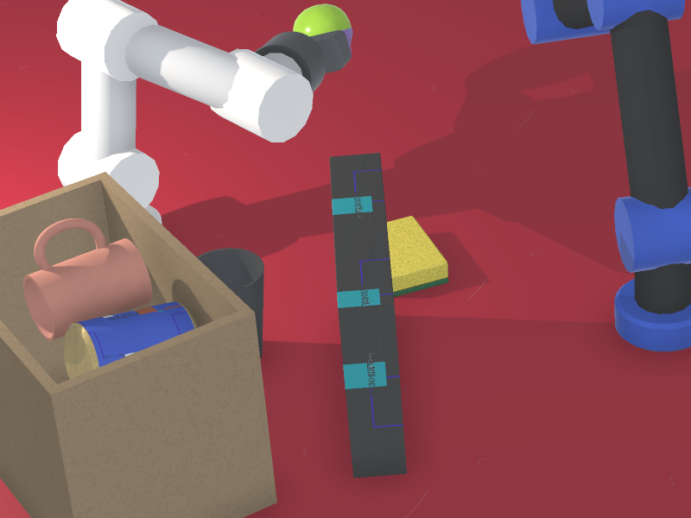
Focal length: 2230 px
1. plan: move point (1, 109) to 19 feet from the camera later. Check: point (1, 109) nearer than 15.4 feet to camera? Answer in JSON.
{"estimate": true}
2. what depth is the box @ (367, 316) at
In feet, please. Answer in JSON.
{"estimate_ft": 6.6}
